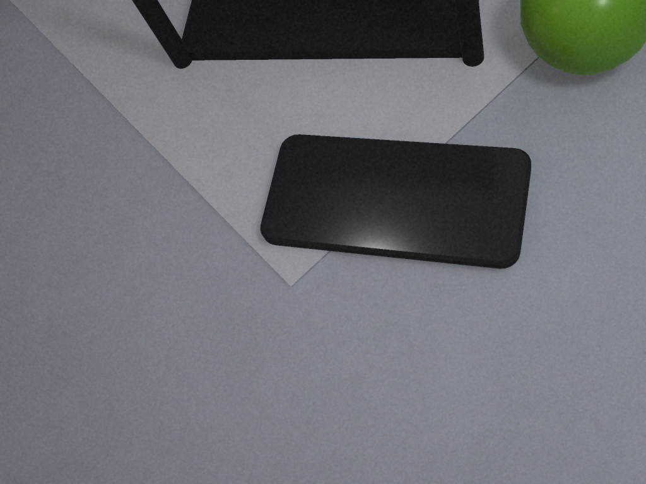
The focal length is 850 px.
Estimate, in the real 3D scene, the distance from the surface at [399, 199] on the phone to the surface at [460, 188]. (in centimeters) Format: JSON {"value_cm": 3.6}
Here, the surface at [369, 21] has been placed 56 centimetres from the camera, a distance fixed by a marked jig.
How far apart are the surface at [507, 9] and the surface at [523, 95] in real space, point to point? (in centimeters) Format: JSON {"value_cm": 6.6}
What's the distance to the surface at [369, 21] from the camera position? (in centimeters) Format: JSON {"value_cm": 56}
